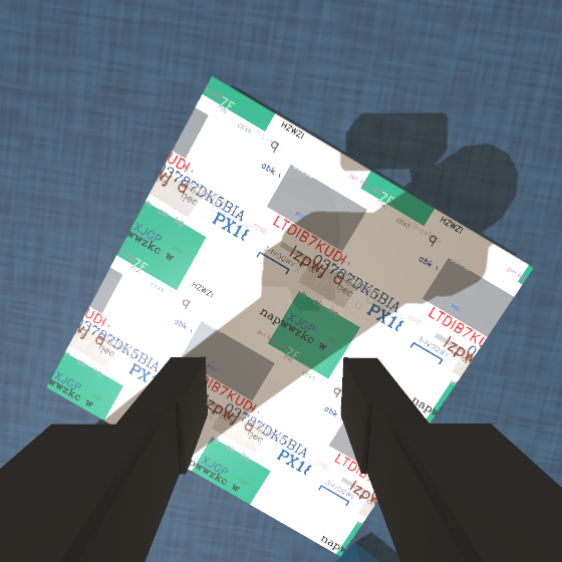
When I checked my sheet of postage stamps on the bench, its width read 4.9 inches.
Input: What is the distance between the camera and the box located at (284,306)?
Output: Depth: 6.6 inches.
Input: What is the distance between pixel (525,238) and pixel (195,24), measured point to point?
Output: Around 9.7 inches.
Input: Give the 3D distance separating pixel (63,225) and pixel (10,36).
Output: The distance is about 4.8 inches.
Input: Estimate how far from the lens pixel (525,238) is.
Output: Around 7.2 inches.
